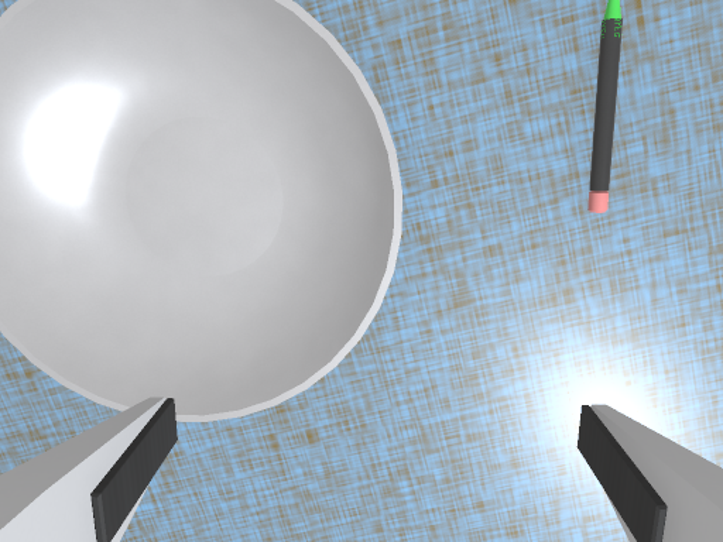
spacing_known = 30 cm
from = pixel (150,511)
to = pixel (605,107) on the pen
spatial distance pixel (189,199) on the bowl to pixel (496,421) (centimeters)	18
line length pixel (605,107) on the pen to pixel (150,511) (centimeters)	30
